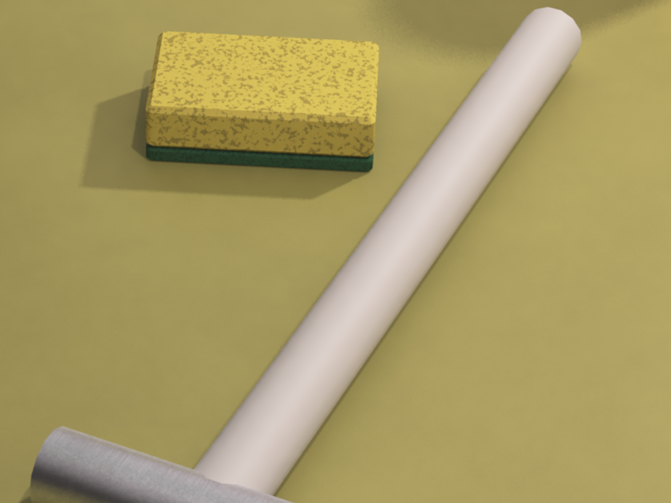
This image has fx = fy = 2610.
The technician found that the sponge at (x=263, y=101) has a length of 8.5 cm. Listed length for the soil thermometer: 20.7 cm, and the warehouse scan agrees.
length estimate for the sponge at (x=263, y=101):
8.5 cm
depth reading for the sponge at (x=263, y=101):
97.5 cm
